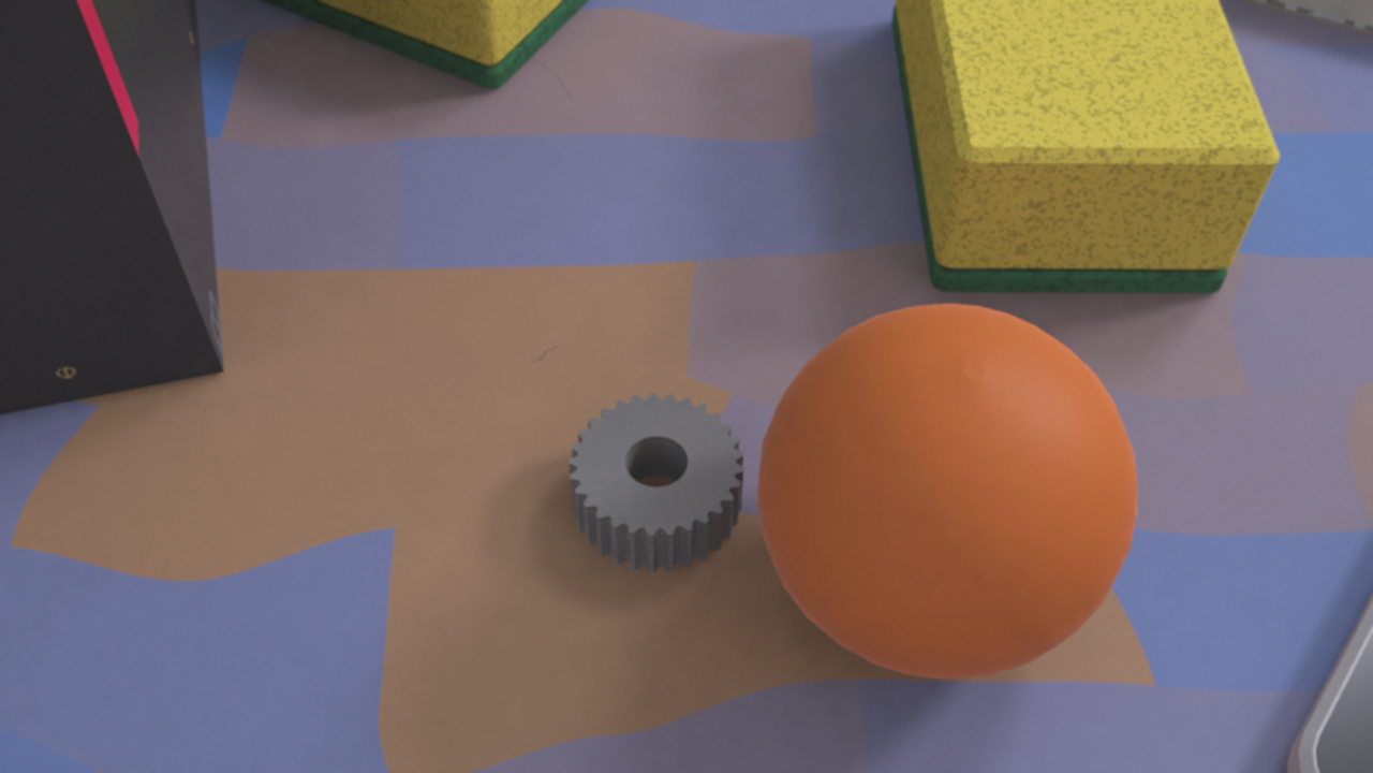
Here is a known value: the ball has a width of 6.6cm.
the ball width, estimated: 6.6cm
